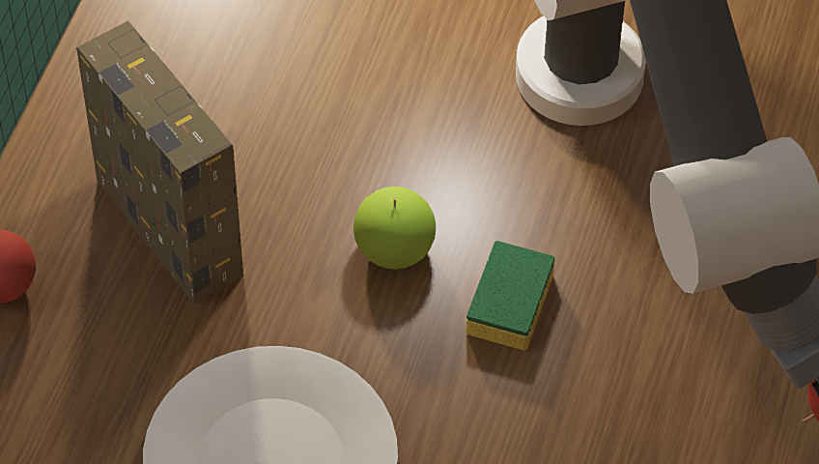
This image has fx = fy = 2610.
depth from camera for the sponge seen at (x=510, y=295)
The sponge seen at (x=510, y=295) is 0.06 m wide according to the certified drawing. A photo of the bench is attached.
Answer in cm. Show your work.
True size = 6.0 cm, as given
Endpoints: (479, 283), (542, 306)
Size in pixels = sqrt((542 - 479)^2 + (306 - 283)^2) = 67 px
Depth = focal length * true size / size in pixels = 2610 * 6.0 / 67 = 233.7 cm
